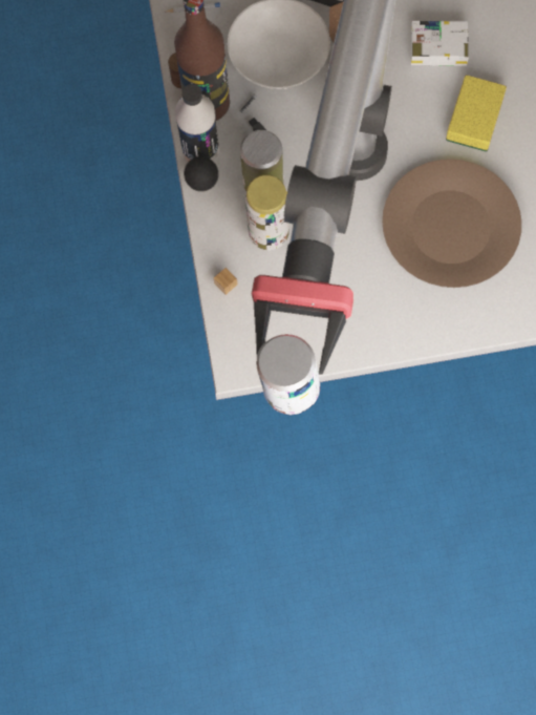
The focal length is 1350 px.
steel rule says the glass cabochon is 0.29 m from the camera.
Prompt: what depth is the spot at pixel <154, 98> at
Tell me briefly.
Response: That's 3.19 m.

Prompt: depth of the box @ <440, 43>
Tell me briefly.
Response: Its depth is about 2.26 m.

